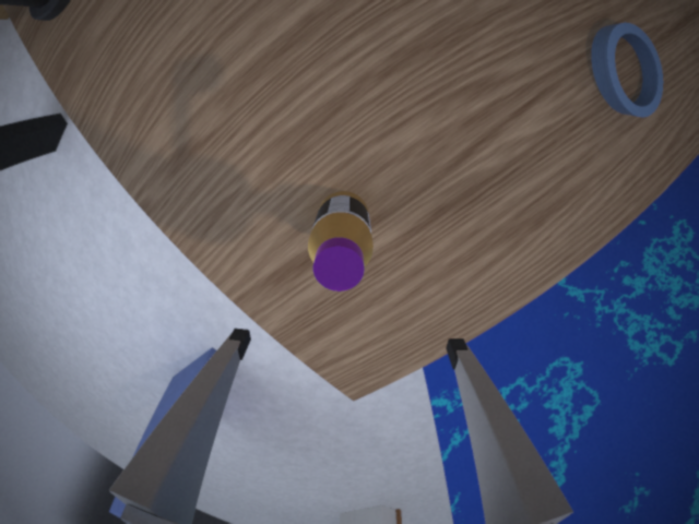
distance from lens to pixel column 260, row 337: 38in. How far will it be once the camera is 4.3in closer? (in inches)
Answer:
33.7in
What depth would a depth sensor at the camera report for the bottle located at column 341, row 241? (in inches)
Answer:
5.2in
